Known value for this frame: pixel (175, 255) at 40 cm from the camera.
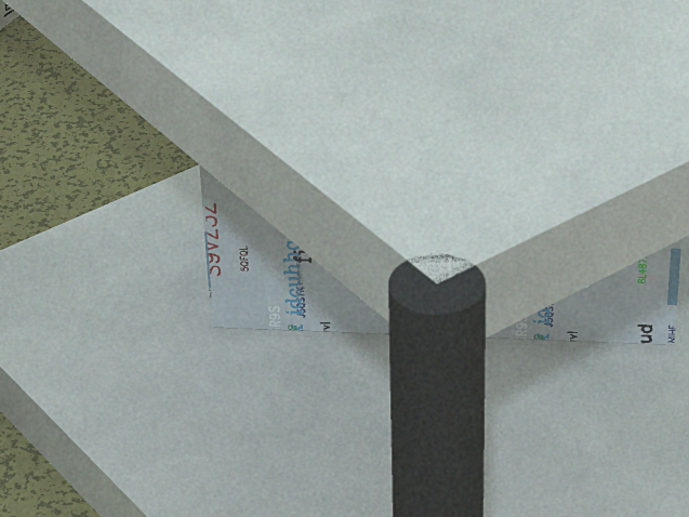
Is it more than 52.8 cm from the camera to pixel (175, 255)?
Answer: no
